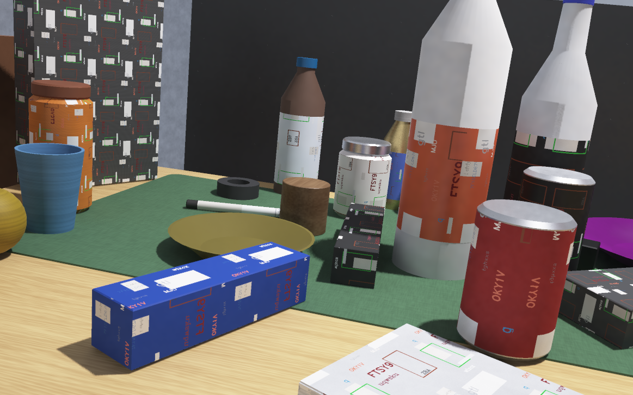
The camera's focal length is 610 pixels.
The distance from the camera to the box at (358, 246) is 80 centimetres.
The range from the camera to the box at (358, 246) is 80 centimetres.
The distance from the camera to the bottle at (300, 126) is 121.3 centimetres.
